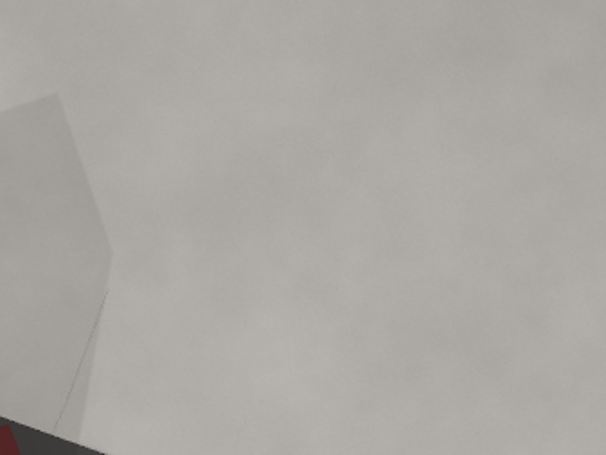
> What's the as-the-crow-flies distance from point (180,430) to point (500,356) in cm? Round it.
Close to 12 centimeters.
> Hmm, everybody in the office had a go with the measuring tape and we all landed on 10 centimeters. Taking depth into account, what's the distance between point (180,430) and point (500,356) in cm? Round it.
10 centimeters
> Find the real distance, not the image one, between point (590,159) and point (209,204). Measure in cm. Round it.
It comes to 11 centimeters.
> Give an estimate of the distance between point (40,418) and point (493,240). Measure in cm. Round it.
15 centimeters
